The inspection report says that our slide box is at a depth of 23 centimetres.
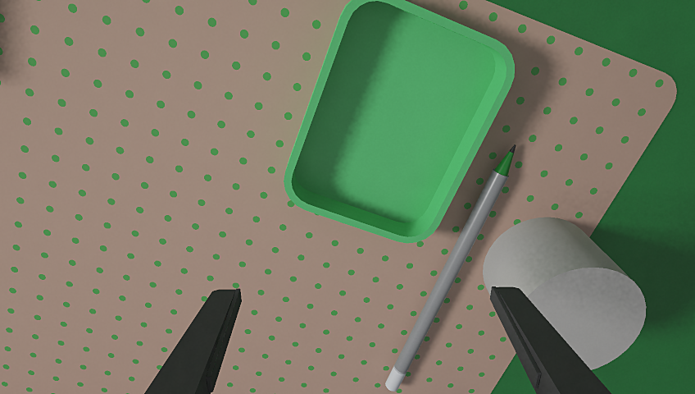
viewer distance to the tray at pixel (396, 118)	20.1 centimetres.
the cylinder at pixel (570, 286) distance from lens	18.7 centimetres.
